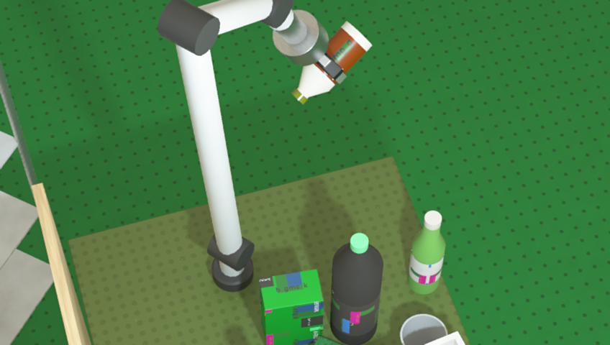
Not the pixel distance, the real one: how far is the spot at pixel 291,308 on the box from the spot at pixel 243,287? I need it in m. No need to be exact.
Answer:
0.2 m
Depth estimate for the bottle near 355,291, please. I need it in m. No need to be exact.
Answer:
2.3 m
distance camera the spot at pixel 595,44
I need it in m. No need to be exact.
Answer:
3.8 m
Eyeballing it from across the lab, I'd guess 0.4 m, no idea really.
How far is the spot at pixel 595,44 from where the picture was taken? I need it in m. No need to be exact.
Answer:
3.8 m
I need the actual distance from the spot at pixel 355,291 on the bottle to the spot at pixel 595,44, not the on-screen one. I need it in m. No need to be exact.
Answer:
1.7 m
